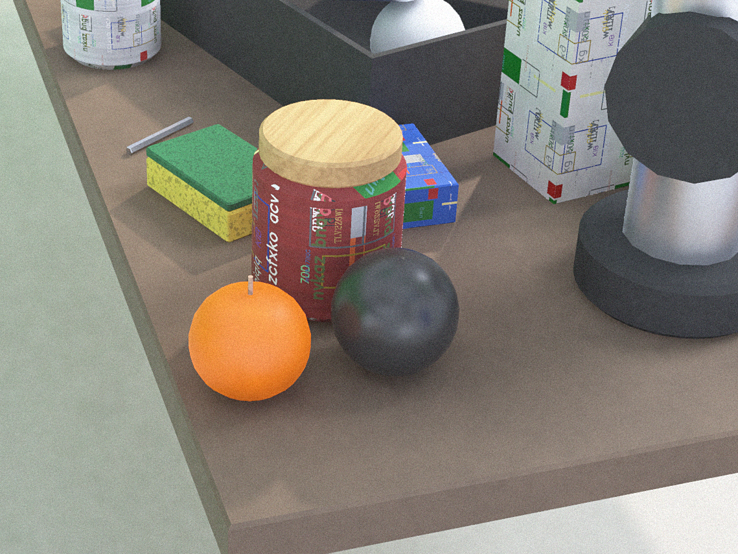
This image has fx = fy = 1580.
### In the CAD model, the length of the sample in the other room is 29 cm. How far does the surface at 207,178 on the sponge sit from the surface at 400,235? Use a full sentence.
The surface at 207,178 on the sponge and the surface at 400,235 are 13.9 cm apart.

